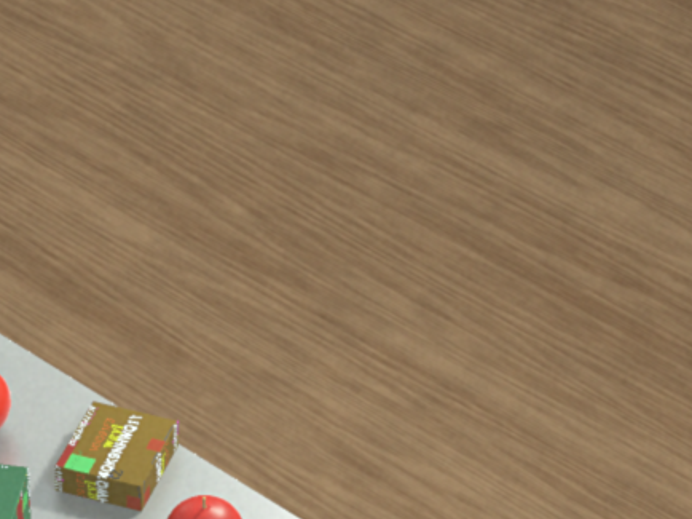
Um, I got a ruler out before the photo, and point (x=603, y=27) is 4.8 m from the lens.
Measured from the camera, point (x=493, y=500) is 4.11 m away.
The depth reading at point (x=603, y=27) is 4.8 m.
